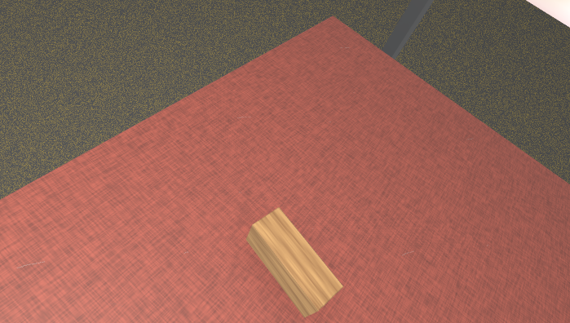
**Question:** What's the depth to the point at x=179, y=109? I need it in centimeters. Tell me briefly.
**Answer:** The point at x=179, y=109 sits about 45 cm away.

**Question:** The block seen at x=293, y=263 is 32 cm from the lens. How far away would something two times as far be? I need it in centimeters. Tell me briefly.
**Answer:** It works out to 64 cm.

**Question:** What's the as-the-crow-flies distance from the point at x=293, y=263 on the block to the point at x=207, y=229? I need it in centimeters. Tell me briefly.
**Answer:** It comes to 11.2 cm.

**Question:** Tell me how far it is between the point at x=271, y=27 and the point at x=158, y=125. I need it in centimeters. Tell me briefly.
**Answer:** Straight line: 175.2 cm.

